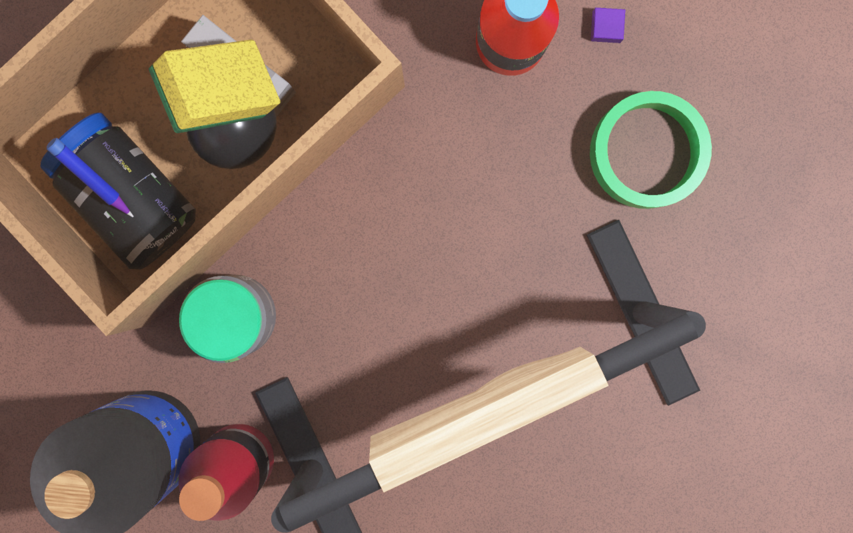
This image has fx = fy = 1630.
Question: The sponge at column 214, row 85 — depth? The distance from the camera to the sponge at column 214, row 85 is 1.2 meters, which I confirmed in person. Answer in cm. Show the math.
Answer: Depth ≈ 120.0 cm (from the question)
There's nothing to calculate: the depth is 120.0 cm.
